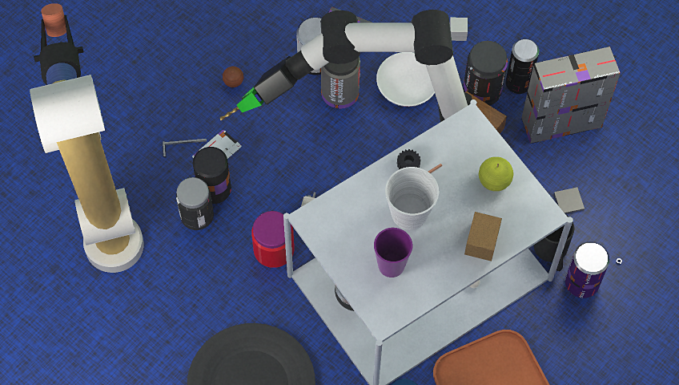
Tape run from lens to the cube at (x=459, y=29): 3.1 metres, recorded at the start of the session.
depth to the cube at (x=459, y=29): 3.1 metres
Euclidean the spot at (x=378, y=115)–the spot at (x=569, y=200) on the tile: 0.42 metres
